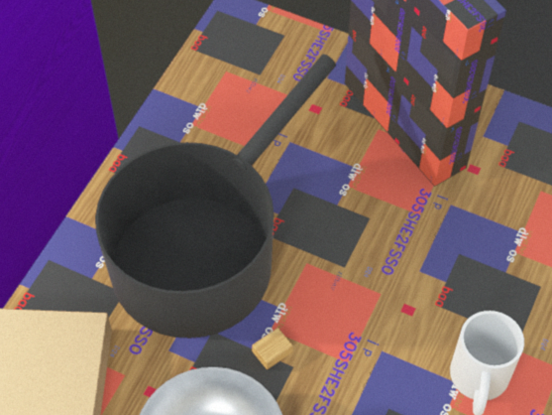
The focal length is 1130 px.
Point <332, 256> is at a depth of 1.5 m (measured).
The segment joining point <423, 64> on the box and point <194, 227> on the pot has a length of 0.37 m.
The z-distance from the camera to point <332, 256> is 1.5 m.
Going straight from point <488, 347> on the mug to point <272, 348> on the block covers 0.27 m.
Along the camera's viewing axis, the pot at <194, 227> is 1.52 m out.
